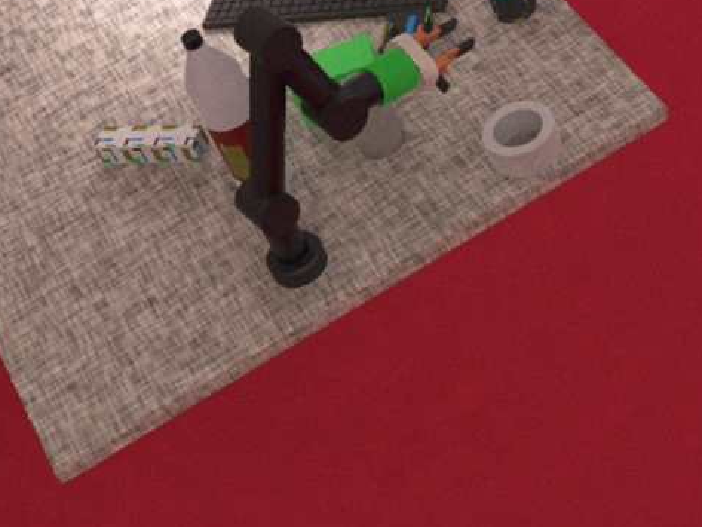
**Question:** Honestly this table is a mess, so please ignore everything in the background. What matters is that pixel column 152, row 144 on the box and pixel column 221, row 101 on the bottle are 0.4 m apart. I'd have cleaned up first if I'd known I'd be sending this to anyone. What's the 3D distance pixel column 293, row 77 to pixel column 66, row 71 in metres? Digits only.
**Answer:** 1.14

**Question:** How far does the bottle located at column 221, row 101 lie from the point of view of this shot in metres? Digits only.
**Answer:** 4.27

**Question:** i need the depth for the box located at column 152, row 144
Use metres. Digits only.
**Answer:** 4.63

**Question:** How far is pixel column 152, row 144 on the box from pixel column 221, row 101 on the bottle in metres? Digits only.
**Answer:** 0.4

